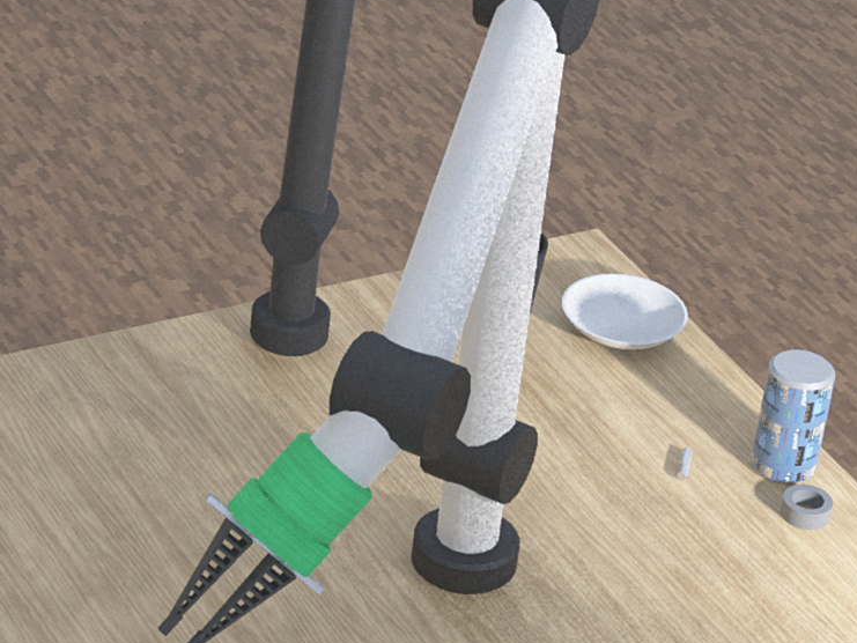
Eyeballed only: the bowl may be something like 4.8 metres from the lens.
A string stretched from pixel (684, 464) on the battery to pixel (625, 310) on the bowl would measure 0.3 metres.
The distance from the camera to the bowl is 3.5 metres.
